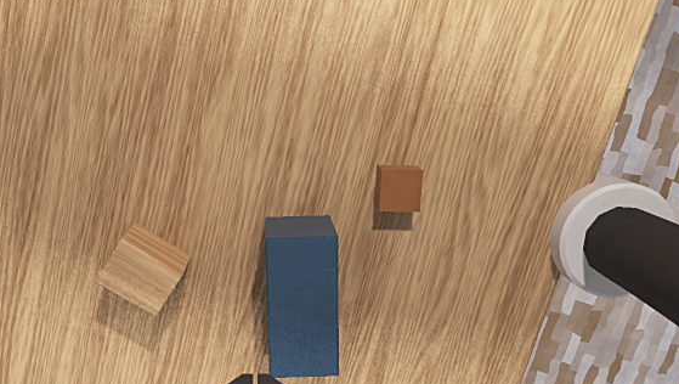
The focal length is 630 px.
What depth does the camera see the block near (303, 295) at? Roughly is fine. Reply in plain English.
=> Seen from the camera, the block near (303, 295) lies at a depth of 0.44m.
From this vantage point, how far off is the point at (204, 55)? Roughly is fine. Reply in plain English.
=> The distance between the lens and the point at (204, 55) is 0.46m.
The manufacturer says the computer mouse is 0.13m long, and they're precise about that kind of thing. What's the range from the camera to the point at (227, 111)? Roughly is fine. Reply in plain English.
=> Measured from the camera, the point at (227, 111) is 0.47m away.
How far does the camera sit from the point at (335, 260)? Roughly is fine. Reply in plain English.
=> The depth of the point at (335, 260) is 0.44m.
